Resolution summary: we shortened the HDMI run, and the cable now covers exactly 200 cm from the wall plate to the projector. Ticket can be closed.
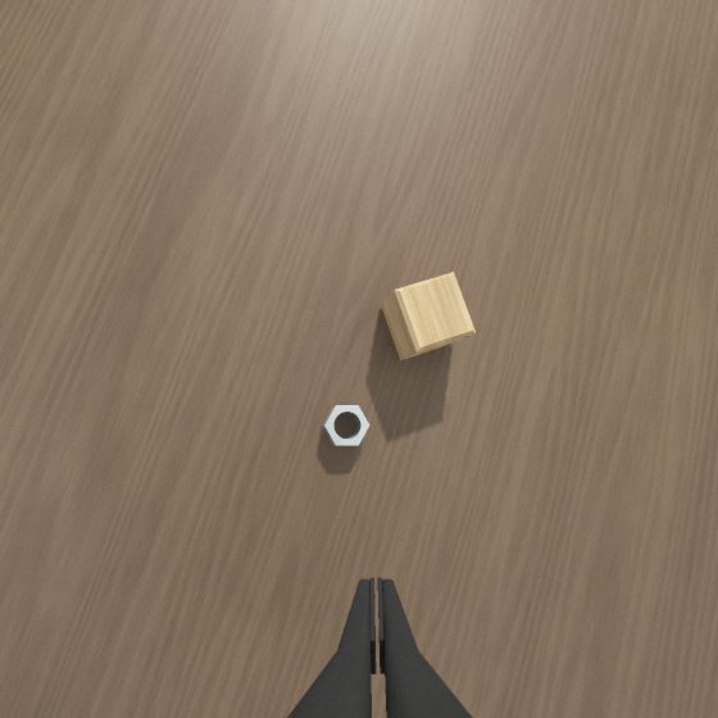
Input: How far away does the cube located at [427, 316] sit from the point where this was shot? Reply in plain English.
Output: Close to 16.2 cm.
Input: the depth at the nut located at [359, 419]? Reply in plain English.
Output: The depth is 16.7 cm.
